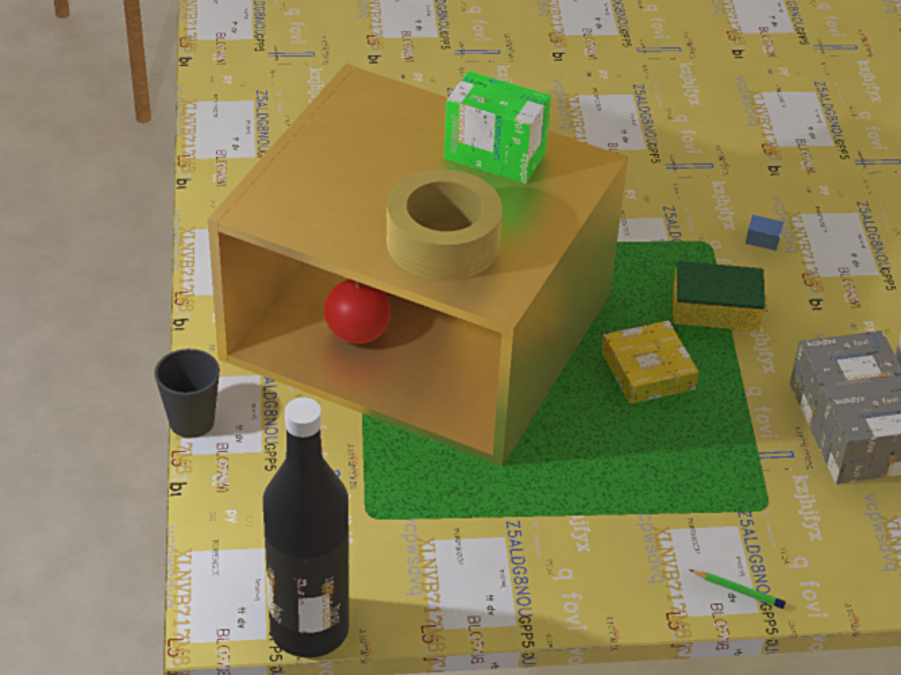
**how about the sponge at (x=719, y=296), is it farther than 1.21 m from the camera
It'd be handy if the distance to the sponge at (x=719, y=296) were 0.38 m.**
Yep

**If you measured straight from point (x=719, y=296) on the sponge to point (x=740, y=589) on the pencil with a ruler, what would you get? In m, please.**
0.39

